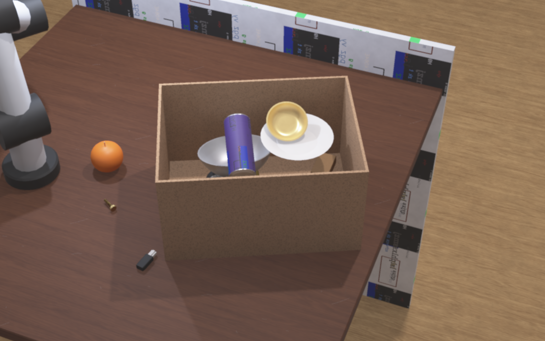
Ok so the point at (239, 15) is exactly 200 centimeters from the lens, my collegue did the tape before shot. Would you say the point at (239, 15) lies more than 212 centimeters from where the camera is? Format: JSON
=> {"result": false}
